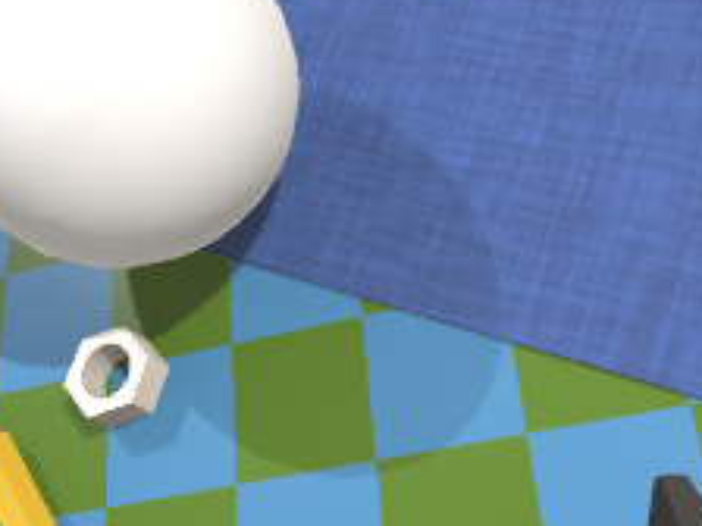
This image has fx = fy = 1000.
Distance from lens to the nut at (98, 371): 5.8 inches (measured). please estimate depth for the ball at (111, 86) 4.4 inches
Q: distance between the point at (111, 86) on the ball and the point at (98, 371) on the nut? 2 inches
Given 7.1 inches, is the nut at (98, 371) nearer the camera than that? Yes
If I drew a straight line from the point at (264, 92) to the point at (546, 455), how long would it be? 2.2 inches
